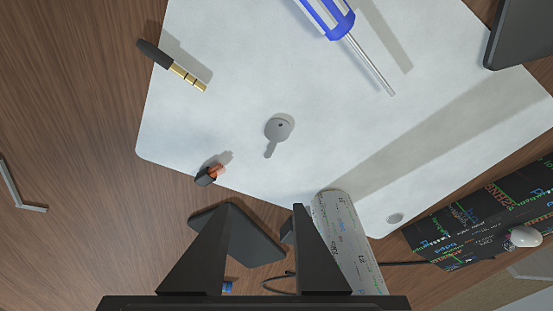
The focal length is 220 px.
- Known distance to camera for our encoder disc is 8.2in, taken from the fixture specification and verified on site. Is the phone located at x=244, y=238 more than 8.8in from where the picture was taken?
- Yep
